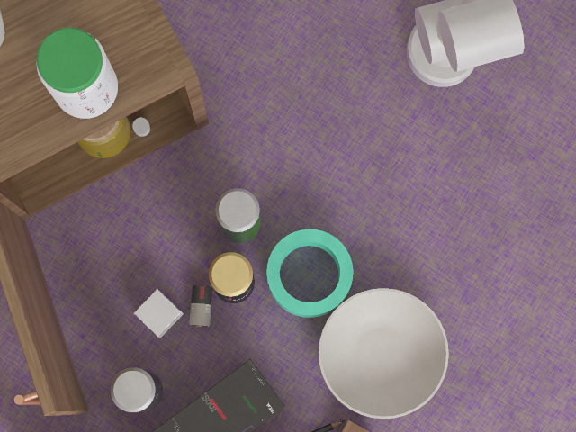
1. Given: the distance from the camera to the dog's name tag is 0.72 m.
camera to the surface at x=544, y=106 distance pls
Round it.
approx. 2 m
